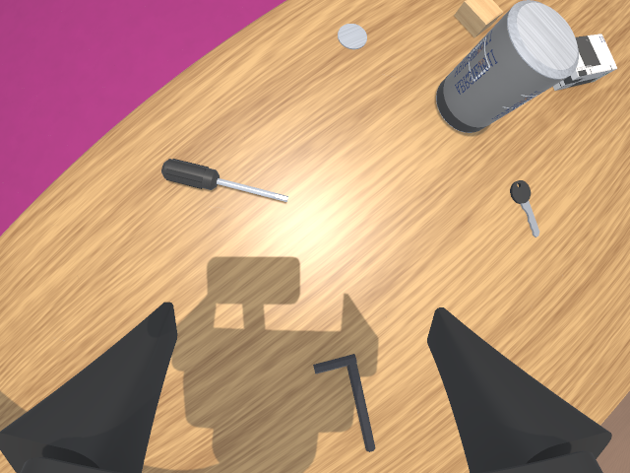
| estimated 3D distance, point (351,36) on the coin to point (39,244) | 321 mm |
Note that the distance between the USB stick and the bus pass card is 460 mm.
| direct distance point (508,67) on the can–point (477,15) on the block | 132 mm |
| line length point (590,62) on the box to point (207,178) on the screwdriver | 355 mm |
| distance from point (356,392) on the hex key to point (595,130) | 339 mm |
